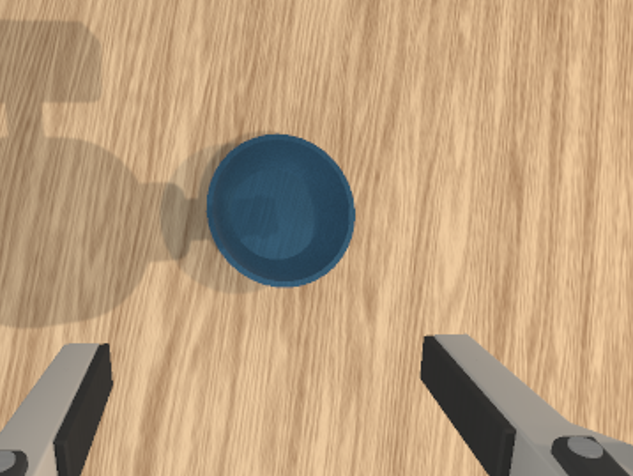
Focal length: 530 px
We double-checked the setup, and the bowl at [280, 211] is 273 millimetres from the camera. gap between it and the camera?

It's 273 millimetres.

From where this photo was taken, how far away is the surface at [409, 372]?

293 millimetres from the camera.

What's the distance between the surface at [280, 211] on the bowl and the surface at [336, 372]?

Straight line: 88 millimetres.

